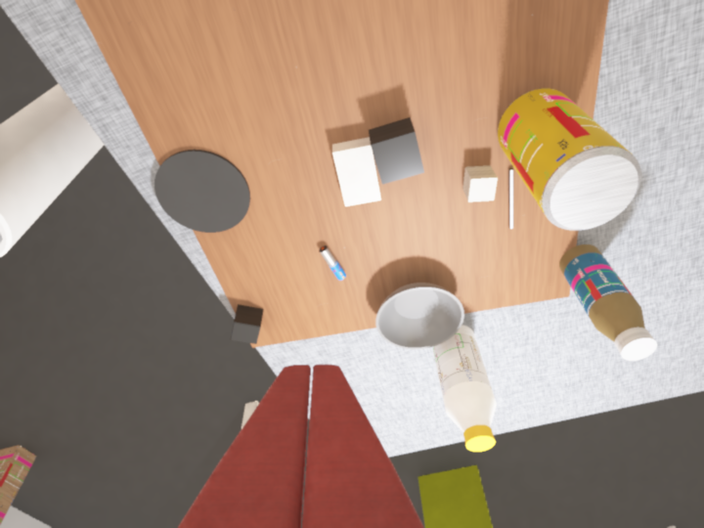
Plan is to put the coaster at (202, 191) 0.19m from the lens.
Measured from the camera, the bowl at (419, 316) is 0.555m away.
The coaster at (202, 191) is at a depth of 0.439m.
